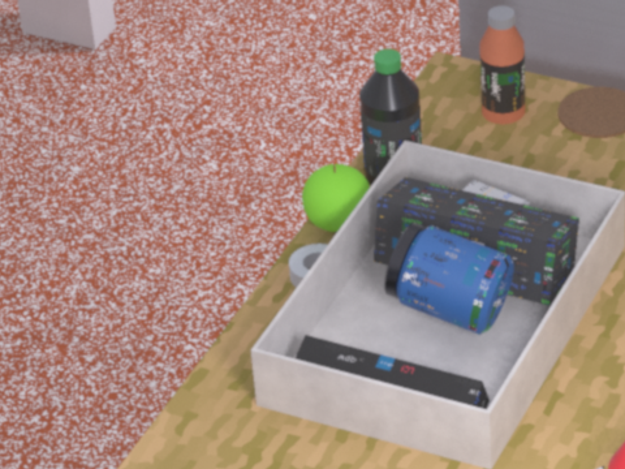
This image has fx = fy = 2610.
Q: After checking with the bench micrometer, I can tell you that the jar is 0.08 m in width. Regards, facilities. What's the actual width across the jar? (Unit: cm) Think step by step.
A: Actual size ≈ 8.0 cm, as given
So the width is 8.0 cm.
